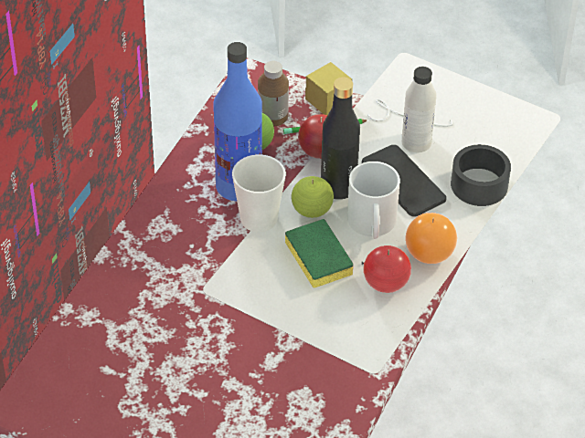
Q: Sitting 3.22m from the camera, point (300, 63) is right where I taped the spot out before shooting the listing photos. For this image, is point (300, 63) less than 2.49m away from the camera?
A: No.
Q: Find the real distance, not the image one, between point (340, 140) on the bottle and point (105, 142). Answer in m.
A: I get 0.43m.
